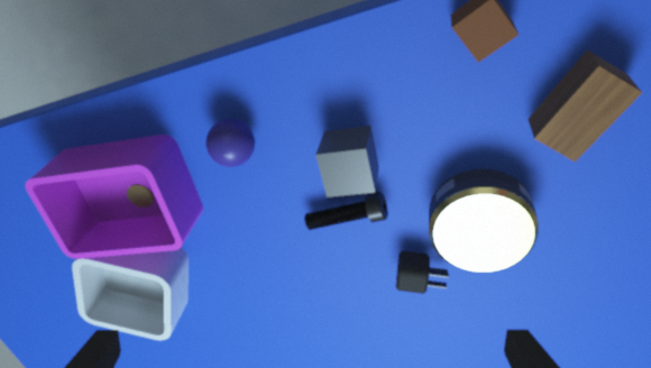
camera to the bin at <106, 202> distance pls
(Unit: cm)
Seen from the camera, the bin at <106, 202> lies at a depth of 52.6 cm.
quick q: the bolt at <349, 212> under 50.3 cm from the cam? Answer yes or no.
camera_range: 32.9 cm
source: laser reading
Yes
